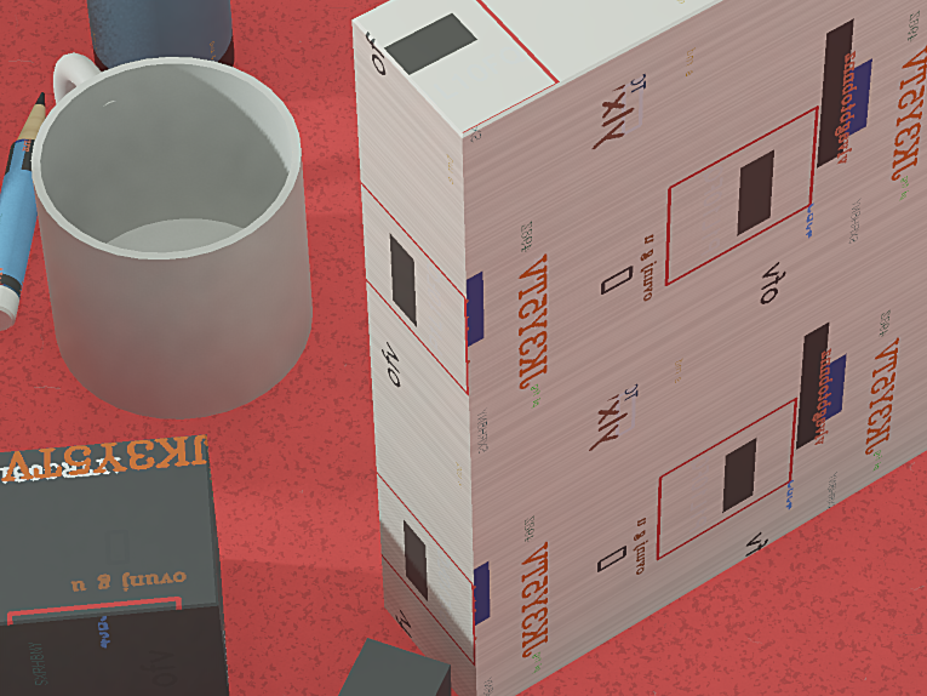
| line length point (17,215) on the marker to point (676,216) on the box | 34 centimetres |
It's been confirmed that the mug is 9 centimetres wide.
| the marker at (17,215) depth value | 148 centimetres |
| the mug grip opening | 9 centimetres |
